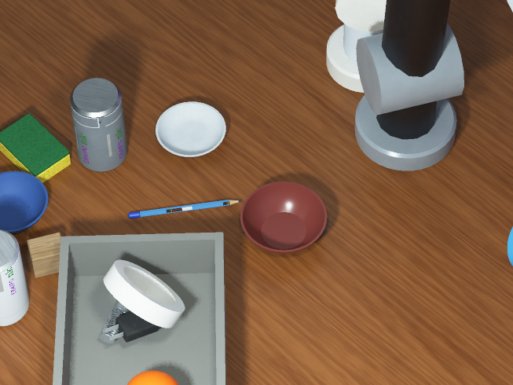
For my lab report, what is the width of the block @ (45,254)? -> 0.04 metres.
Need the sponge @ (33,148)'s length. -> 0.09 metres.
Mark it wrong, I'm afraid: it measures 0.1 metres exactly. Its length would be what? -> 0.1 metres.
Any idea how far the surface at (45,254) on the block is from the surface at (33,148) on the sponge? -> 0.19 metres.
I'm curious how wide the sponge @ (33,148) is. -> 0.07 metres.
